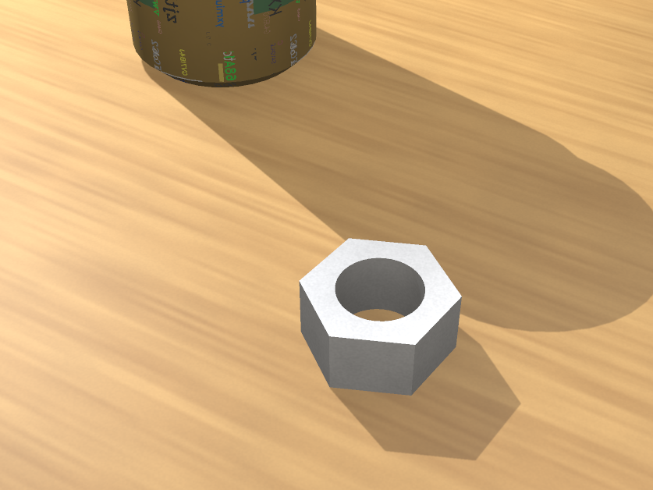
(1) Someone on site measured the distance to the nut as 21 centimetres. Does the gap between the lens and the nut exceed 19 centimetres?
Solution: Yes.
